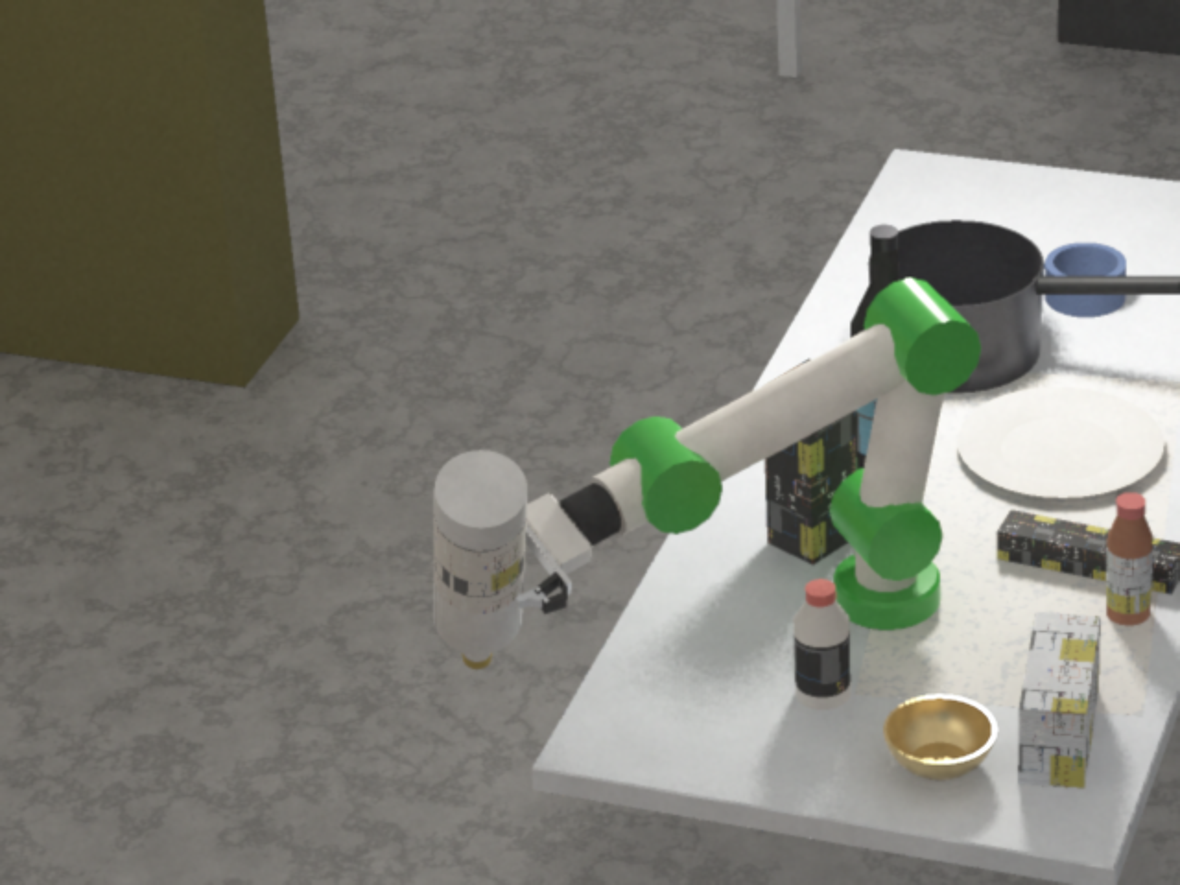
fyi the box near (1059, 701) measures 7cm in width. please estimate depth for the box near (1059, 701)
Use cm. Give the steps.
True size: about 7.0 cm (as stated)
Edge pixels: (1022, 696), (1096, 704)
Apparent size = sqrt((1096 - 1022)^2 + (704 - 696)^2) = 74 px
Focal length: about 3720 px
Distance from the camera = focal length * true size / apparent size = 3720 * 7.0 / 74 = 351.9 cm
